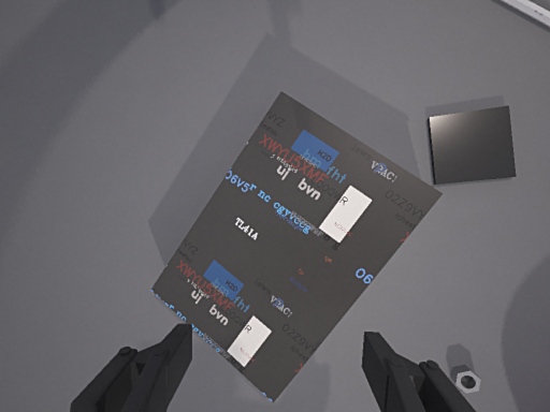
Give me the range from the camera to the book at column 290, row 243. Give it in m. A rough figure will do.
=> Approximately 0.21 m
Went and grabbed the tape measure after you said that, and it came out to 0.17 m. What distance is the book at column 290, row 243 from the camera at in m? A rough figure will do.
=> 0.17 m
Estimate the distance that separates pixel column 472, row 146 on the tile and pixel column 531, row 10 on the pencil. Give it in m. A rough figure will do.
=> Approximately 0.09 m
